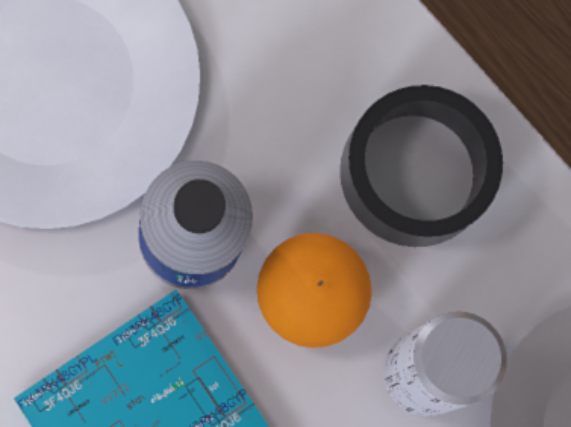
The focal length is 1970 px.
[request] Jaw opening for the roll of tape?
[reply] Approximately 0.102 m.
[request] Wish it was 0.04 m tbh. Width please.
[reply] Maybe 0.102 m.
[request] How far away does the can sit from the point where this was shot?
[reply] Looks like 1.114 m.
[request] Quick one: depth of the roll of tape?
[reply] Roughly 1.256 m from the viewpoint.
